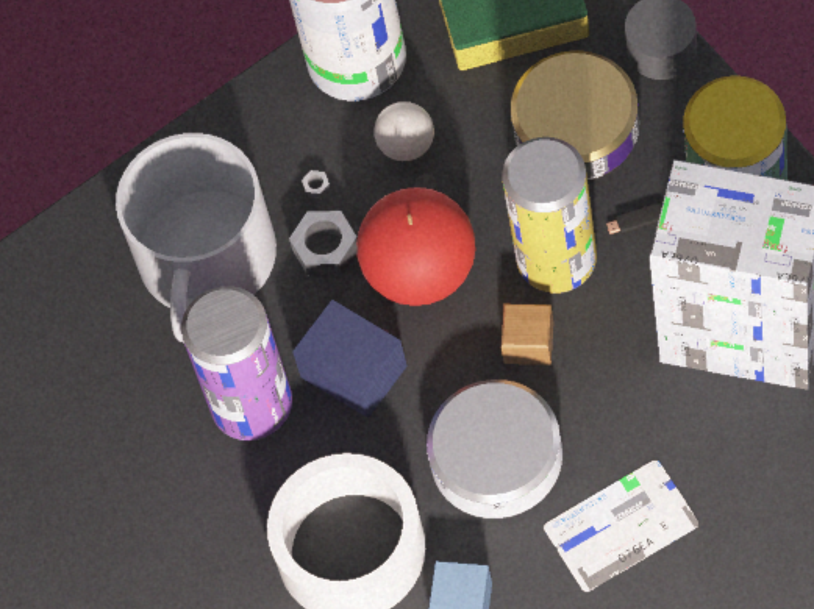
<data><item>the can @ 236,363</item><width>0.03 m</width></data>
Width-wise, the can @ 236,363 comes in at 0.03 m.
